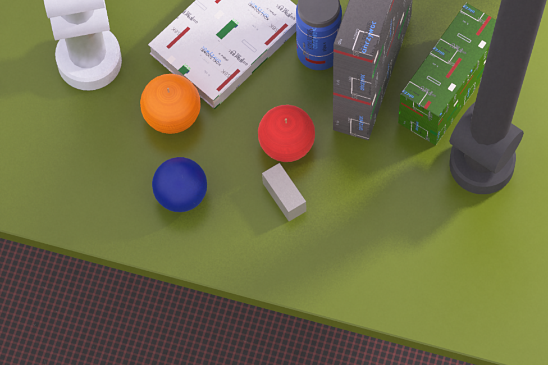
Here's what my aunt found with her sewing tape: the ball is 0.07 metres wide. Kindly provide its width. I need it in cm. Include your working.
Actual span ≈ 7.0 cm (given)
No estimate is needed, so the answer is 7.0 cm.
